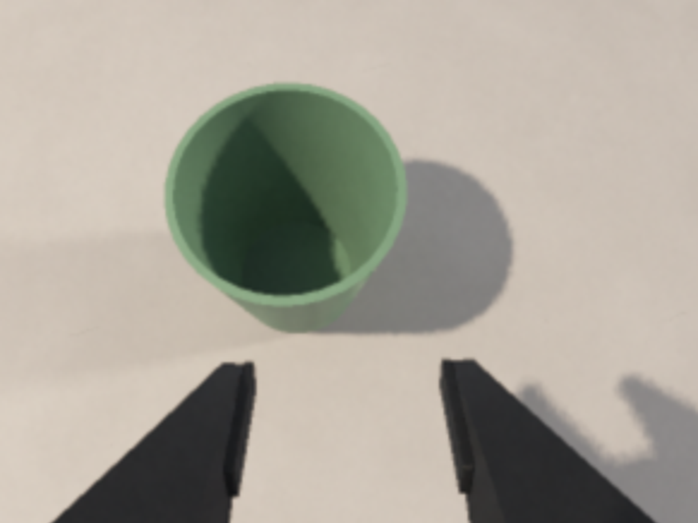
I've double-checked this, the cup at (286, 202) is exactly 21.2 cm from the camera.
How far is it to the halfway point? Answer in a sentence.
It works out to 10.6 cm.
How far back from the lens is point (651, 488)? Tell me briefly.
20.2 cm from the camera.
